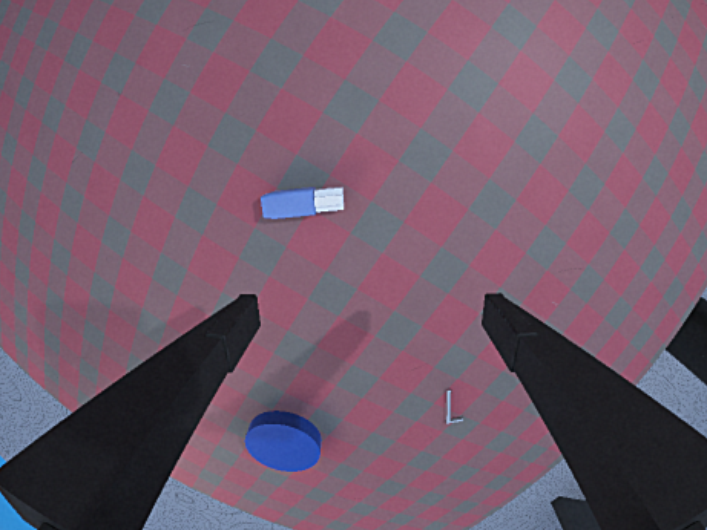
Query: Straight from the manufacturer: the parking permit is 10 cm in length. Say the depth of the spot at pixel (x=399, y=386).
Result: 23.4 cm
